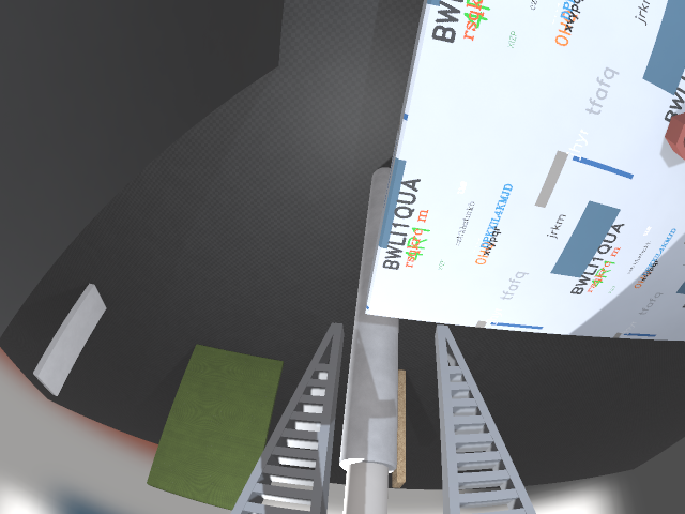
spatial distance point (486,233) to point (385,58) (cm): 90.2
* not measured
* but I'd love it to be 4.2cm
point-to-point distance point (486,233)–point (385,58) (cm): 90.2
